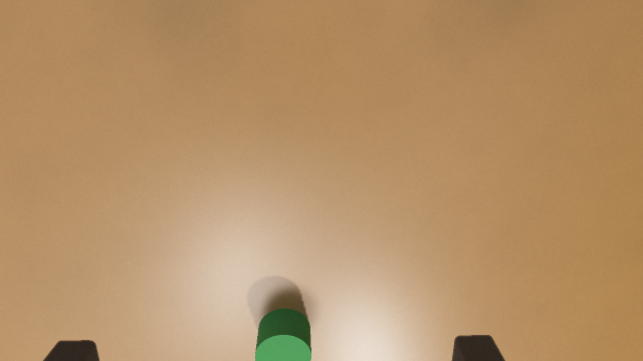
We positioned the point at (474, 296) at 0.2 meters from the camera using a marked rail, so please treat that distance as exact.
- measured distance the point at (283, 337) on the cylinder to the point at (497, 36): 0.145 meters.
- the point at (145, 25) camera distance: 0.15 meters.
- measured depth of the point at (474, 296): 0.2 meters.
